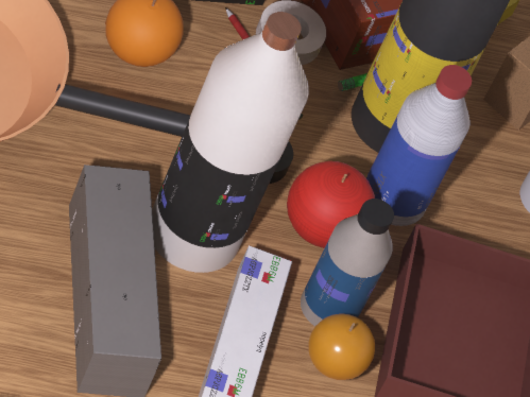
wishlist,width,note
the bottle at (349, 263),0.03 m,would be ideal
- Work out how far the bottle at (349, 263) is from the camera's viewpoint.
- 2.75 m
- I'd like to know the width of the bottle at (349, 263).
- 0.05 m
